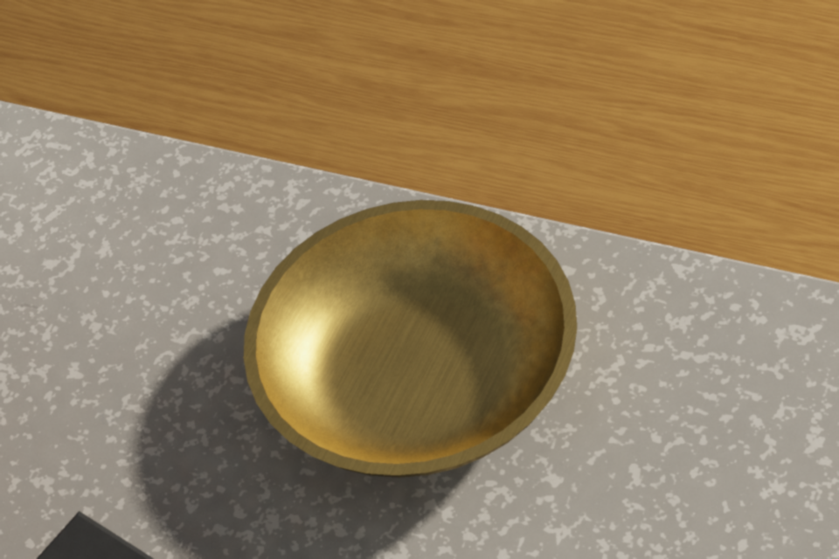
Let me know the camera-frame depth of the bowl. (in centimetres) 50.9 centimeters
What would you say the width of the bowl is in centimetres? 7.8 centimeters
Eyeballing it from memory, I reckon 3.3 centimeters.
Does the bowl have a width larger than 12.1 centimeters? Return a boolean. False
